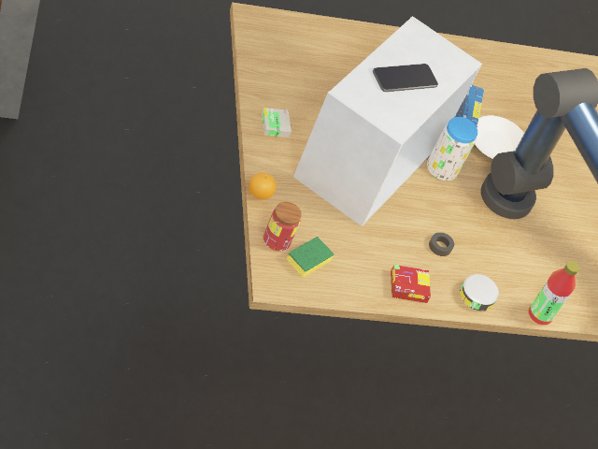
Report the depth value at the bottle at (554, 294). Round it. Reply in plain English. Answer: 3.4 m.
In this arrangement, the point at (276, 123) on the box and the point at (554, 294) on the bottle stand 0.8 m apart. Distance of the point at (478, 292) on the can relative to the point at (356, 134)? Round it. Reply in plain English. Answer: Straight line: 0.5 m.
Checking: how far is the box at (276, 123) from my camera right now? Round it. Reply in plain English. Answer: That's 3.7 m.
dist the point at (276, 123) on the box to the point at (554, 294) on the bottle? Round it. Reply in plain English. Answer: 0.8 m, as you mentioned.
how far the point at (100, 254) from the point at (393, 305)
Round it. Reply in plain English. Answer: I get 1.4 m.
